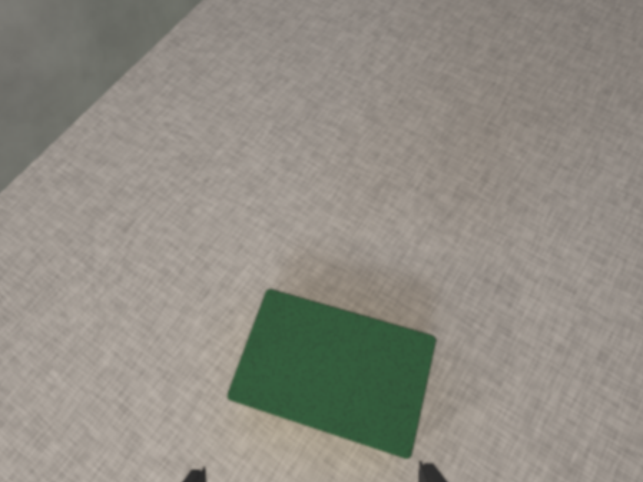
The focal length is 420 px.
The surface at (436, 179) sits 32 cm from the camera.
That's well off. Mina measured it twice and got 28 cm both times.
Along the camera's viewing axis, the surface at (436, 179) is 28 cm out.
